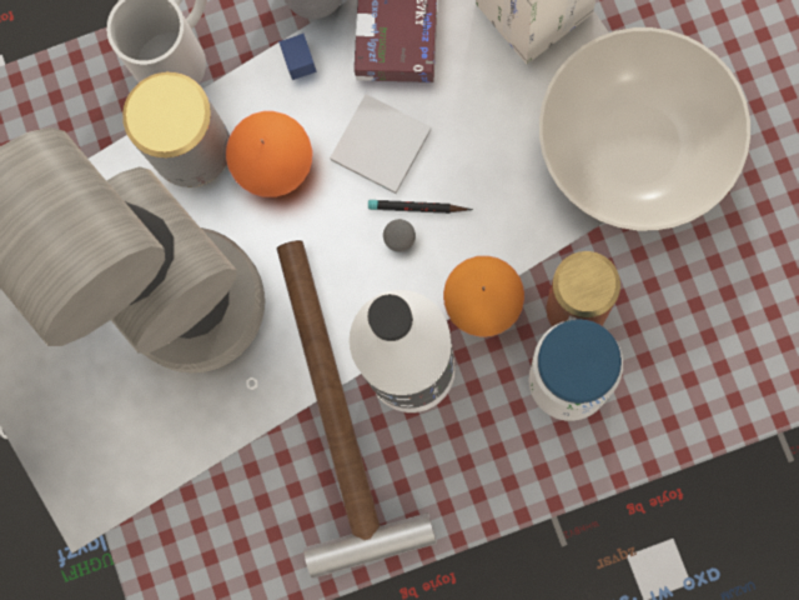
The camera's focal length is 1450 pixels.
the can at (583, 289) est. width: 0.054 meters.
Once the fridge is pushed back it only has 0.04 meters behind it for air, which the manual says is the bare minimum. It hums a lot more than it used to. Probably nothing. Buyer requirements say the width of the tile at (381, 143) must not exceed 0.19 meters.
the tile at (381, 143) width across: 0.068 meters.
